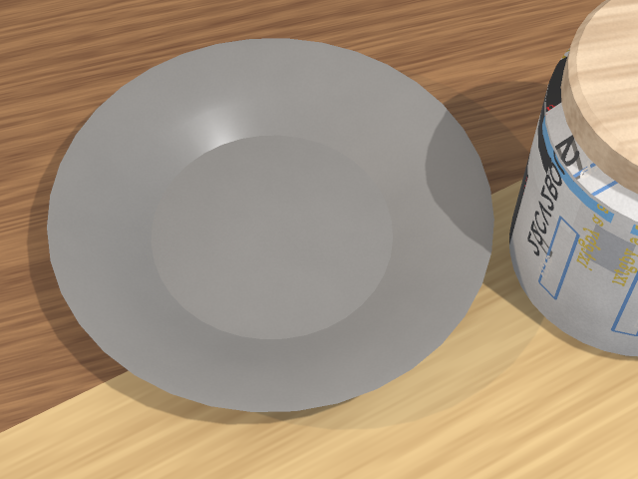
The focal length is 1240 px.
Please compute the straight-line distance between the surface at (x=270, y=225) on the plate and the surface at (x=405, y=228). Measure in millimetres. about 46 millimetres
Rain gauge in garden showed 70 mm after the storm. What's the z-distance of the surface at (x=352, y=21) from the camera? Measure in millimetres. about 483 millimetres
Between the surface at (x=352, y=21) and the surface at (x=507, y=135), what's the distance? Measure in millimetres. about 78 millimetres
